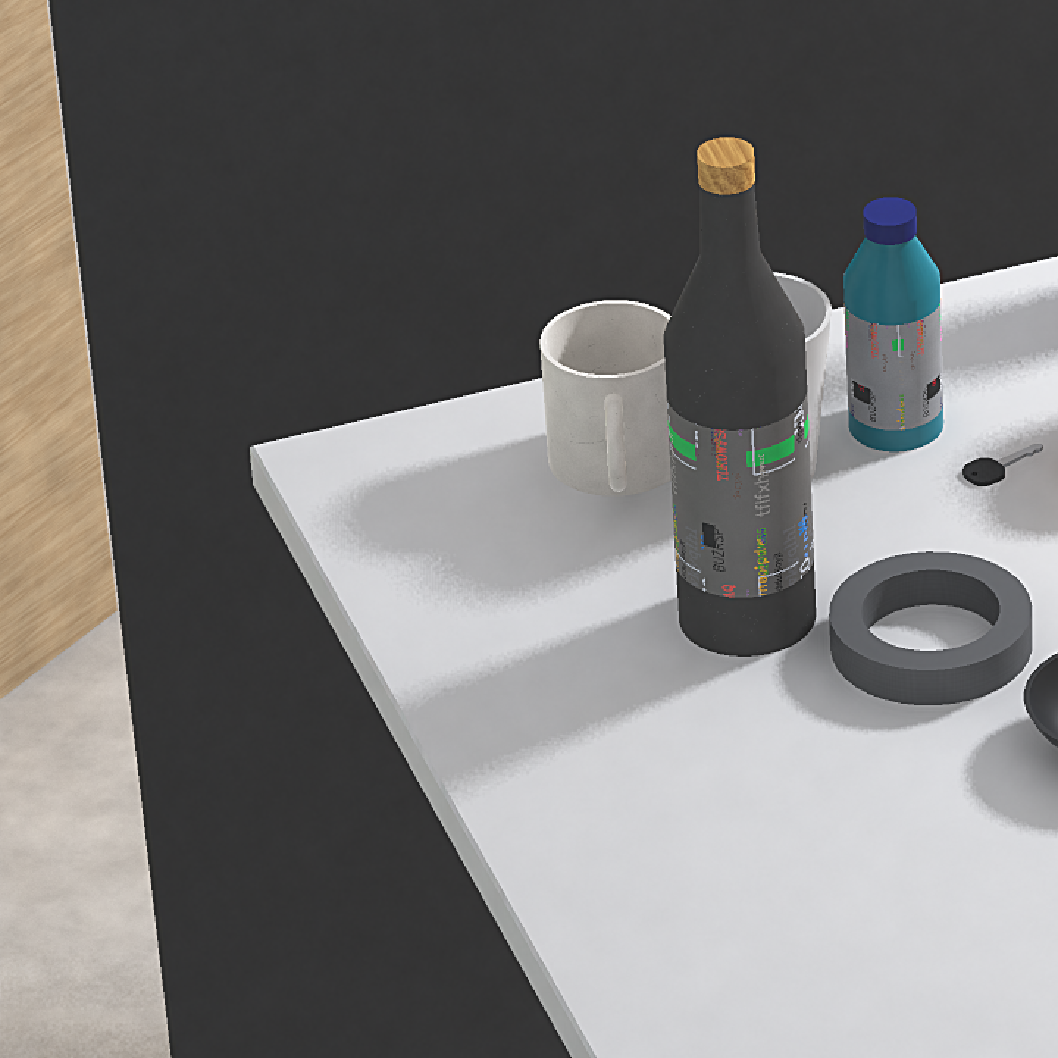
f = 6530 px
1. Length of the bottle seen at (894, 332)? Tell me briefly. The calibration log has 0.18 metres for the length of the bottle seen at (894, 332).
0.18 metres.
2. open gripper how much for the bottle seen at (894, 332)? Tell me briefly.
0.06 metres
